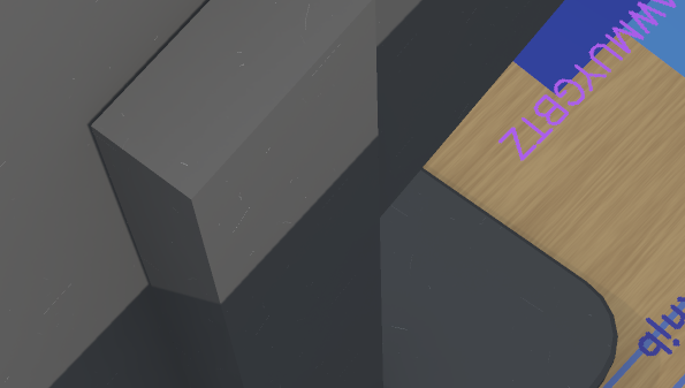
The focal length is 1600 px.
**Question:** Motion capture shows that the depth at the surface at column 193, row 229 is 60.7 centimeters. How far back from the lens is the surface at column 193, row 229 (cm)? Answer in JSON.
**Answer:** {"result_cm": 60.7}

